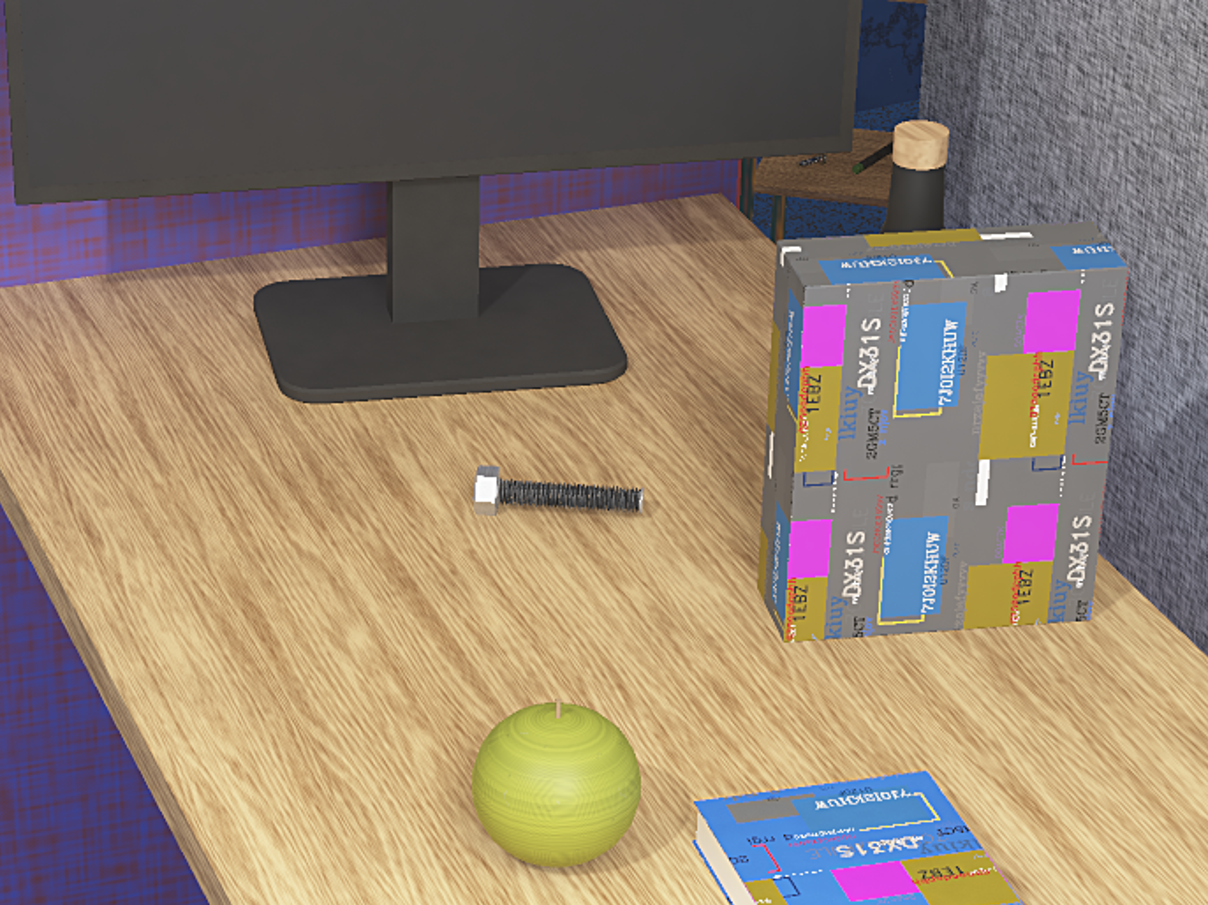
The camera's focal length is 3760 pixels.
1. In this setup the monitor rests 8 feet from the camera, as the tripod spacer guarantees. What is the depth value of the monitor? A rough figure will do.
8 feet.
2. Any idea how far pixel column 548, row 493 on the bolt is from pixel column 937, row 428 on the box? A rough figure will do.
1 foot.
